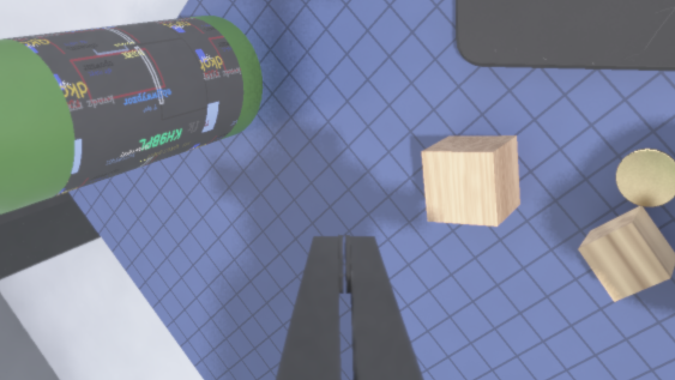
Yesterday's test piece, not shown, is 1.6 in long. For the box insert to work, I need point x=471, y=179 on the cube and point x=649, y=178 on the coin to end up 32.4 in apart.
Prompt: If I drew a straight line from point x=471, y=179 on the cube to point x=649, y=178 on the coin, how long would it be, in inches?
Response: 2.5 in.

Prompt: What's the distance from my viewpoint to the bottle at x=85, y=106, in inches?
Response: 9.7 in.

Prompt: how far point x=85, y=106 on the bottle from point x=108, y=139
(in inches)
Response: 0.7 in.

